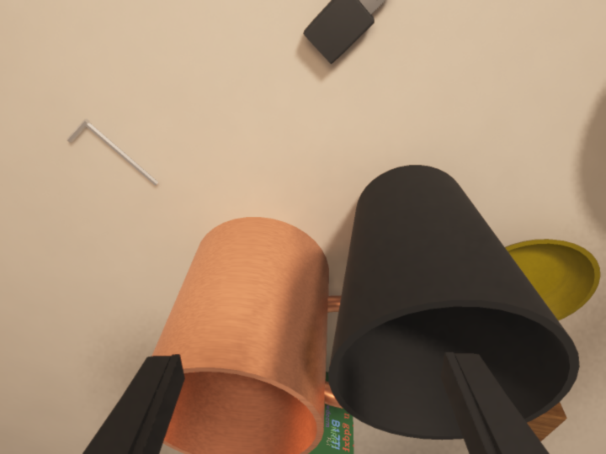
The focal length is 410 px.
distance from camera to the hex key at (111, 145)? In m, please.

0.224

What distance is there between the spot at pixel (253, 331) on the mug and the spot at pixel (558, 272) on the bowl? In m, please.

0.192

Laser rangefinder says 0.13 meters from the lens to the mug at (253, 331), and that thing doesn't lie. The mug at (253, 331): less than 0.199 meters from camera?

Yes

